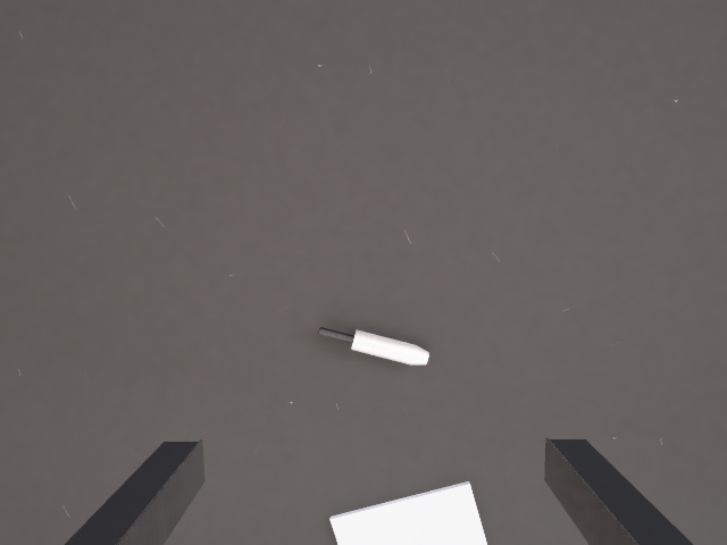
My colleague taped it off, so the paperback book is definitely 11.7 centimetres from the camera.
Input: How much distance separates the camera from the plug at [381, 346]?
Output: About 20.6 centimetres.
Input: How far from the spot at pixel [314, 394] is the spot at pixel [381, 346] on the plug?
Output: About 4.6 centimetres.
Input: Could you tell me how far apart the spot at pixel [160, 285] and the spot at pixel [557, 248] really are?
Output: About 20.1 centimetres.
